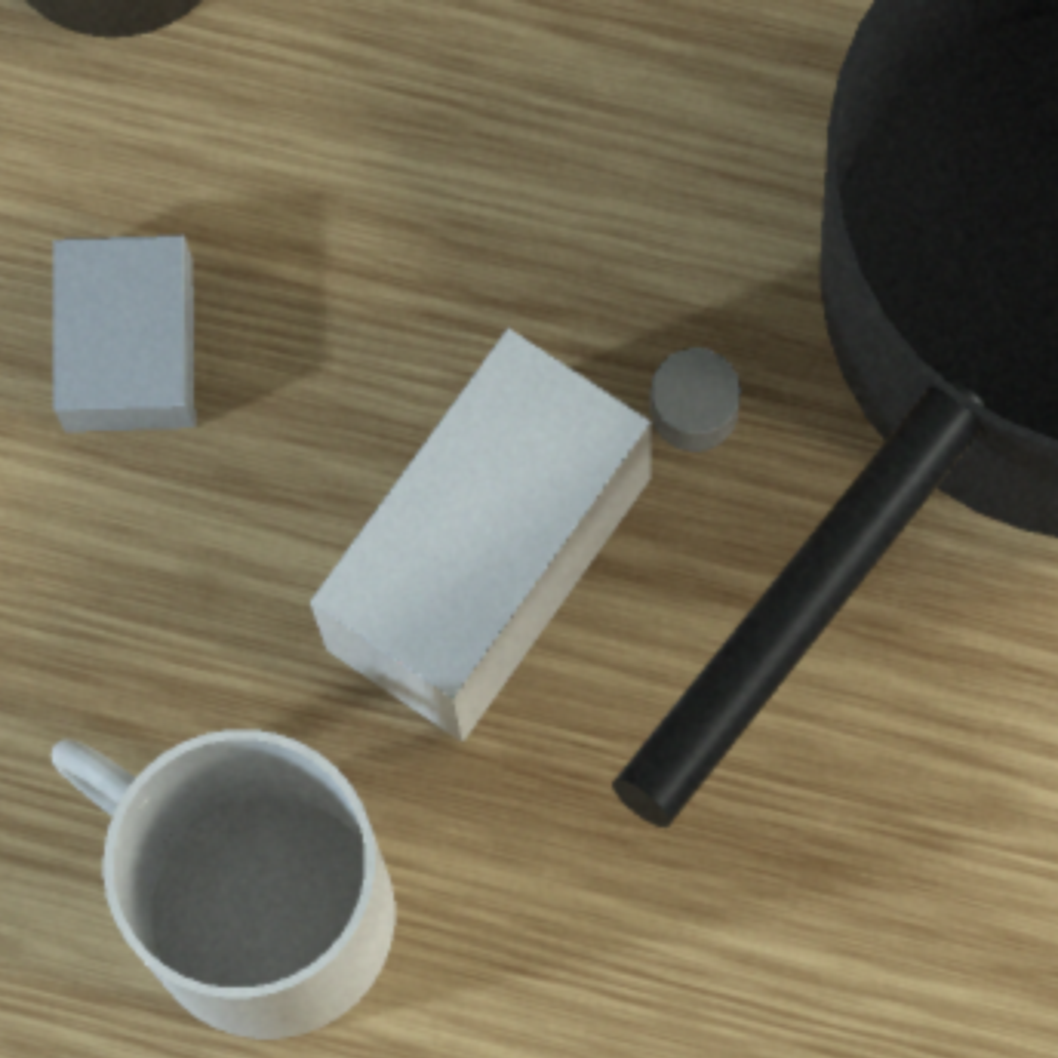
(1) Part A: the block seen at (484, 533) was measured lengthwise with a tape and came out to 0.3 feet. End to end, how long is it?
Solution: That's given as 0.3 feet.
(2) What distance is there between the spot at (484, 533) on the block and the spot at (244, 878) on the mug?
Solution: 0.4 feet
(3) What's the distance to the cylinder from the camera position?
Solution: Depth: 3.3 feet.
